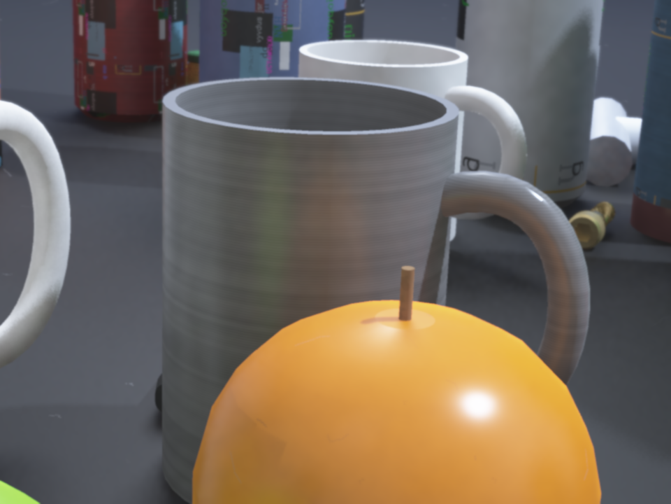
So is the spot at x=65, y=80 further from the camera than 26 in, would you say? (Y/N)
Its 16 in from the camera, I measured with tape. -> N
